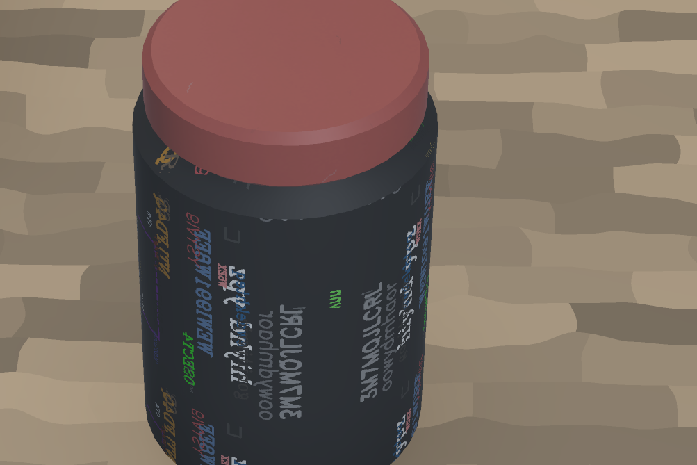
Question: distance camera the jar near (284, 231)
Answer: Maybe 51.8 centimeters.

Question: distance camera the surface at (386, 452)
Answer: Estimated at 57.9 centimeters.

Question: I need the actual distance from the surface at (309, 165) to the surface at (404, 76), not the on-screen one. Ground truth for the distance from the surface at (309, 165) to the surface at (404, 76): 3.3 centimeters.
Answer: I get 3.3 centimeters.

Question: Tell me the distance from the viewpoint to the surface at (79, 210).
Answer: That's 72 centimeters.

